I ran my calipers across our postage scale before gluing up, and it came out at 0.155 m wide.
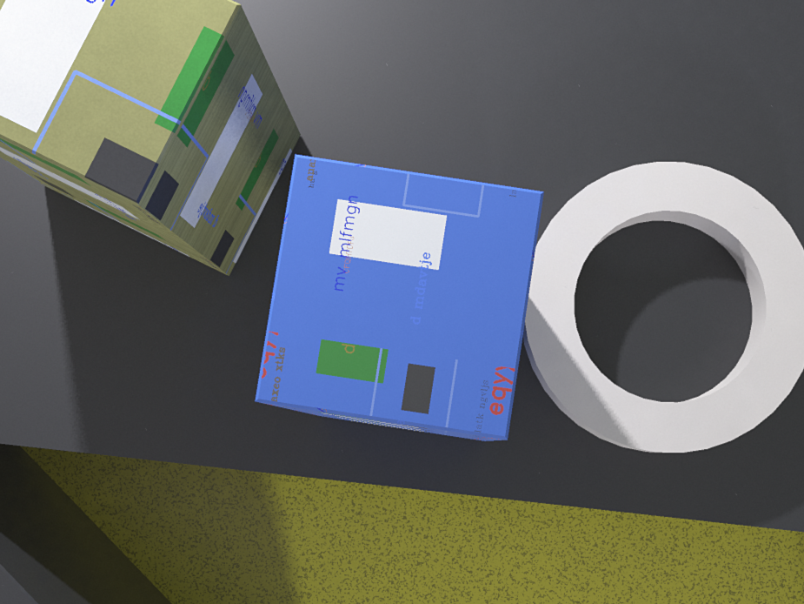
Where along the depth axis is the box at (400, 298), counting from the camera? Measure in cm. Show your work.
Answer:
Actual span ≈ 6.7 cm
Endpoints: (275, 280), (525, 318)
Span in pixels = sqrt((525 - 275)^2 + (318 - 280)^2) = 253 px
Focal length ≈ 1350 px
Depth = focal length * actual span / span in pixels = 1350 * 6.7 / 253 = 35.8 cm
